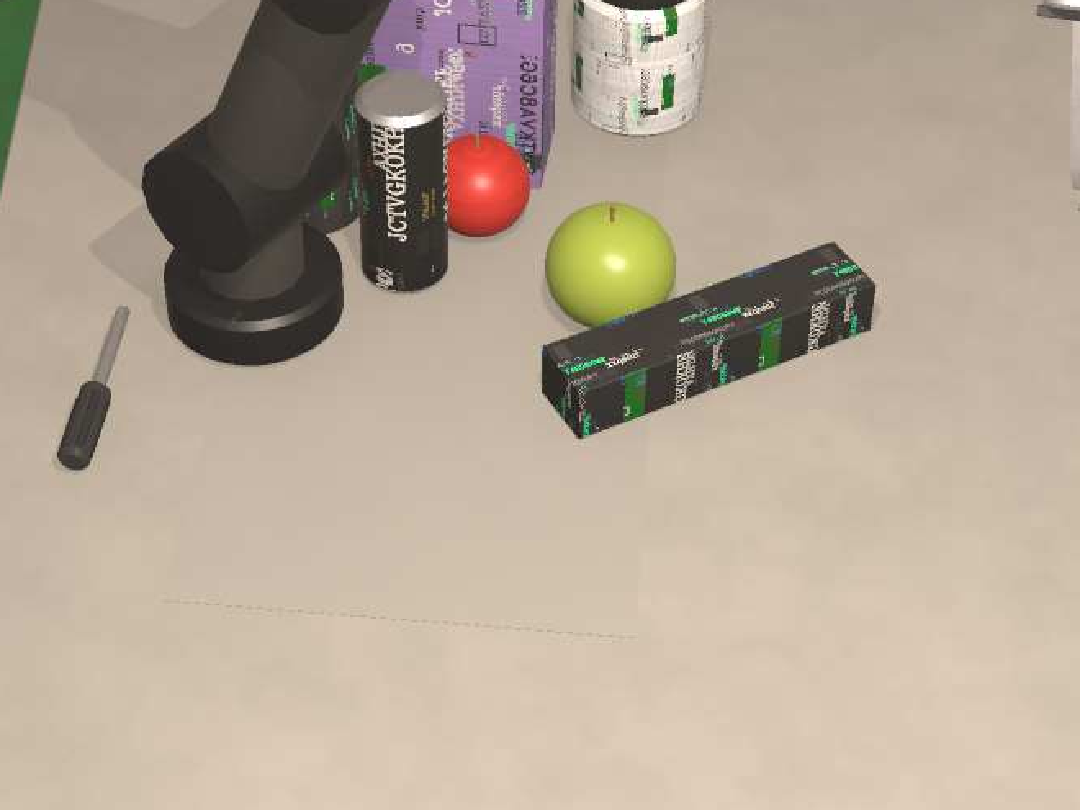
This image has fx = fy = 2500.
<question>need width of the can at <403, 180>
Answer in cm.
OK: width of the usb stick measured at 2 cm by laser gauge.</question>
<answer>5 cm</answer>
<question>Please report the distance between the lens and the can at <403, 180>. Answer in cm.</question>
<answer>145 cm</answer>
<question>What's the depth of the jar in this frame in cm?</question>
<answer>156 cm</answer>
